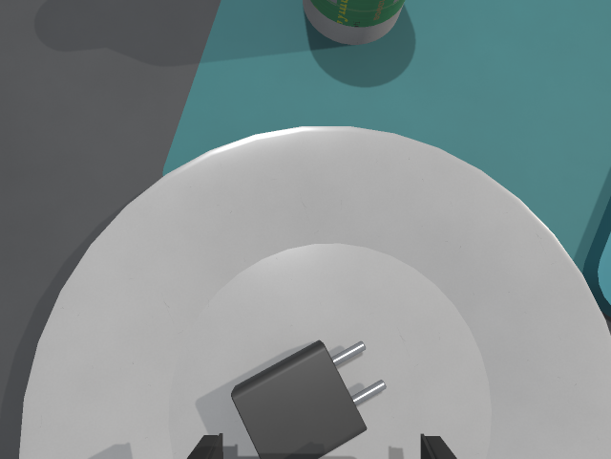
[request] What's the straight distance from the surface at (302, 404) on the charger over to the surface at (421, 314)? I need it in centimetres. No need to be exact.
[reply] 7 cm
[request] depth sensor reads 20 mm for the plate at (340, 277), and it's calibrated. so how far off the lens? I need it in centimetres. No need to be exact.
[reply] 20 mm can't be right. It looks like about 20 cm.
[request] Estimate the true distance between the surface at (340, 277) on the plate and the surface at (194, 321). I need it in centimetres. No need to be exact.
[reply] 7 cm
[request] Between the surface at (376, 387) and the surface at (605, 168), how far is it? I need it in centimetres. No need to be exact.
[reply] 17 cm
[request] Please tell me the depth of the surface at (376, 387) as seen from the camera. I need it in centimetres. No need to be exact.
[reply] 18 cm
